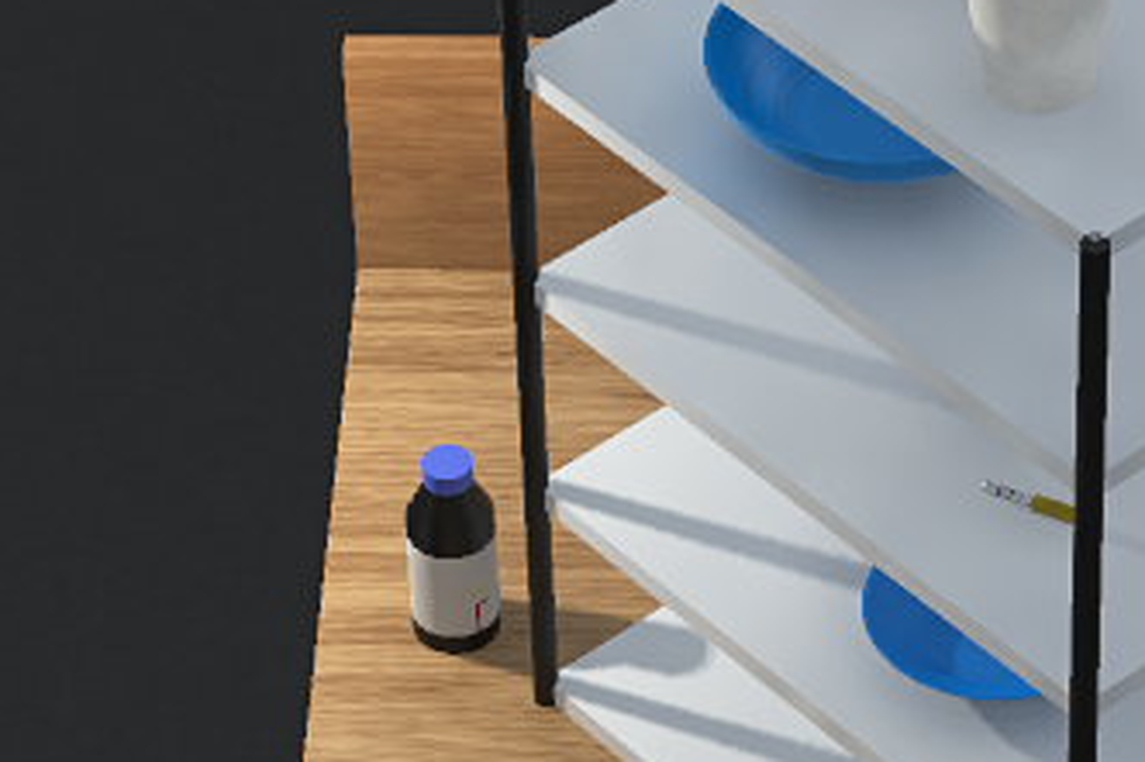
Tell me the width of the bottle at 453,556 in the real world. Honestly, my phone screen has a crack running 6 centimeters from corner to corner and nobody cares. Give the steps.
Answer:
Depth ≈ 374.6 cm
Endpoints: (408, 549), (494, 549)
Apparent size = 494 − 408 = 86 px
Focal length ≈ 6380 px
True size = depth × apparent size / focal length = 374.6 × 86 / 6380 = 5.0 cm
